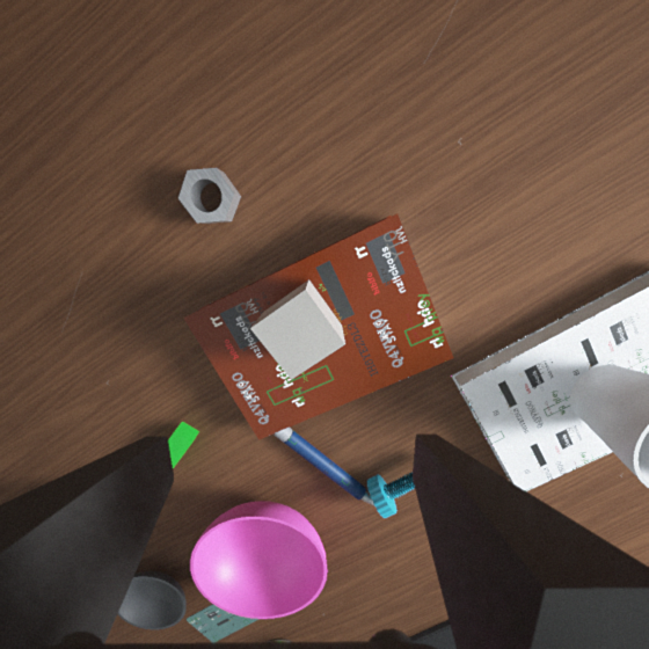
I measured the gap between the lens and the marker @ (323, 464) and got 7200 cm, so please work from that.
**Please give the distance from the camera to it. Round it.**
Roughly 32 cm. The 7200 cm figure must have the wrong number or unit.

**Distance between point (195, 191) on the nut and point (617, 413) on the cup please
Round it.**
~37 cm

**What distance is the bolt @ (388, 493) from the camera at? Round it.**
~32 cm

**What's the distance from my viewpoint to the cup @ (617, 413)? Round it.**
~24 cm

